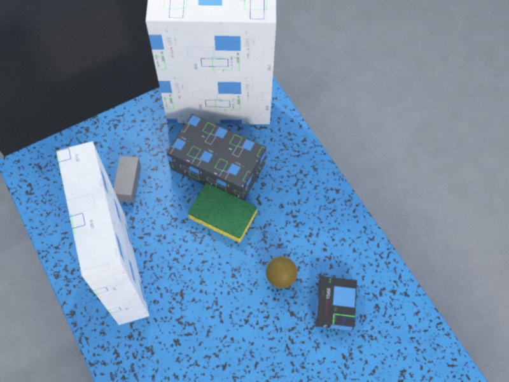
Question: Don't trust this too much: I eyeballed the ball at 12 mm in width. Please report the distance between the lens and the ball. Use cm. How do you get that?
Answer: Real size ≈ 5.5 cm
Edge pixels: (266, 272), (297, 272)
Size in pixels = 297 − 266 = 31 px
Focal length ≈ 640 px
Distance from the camera = focal length × real size / size in pixels = 640 × 5.5 / 31 = 113.5 cm
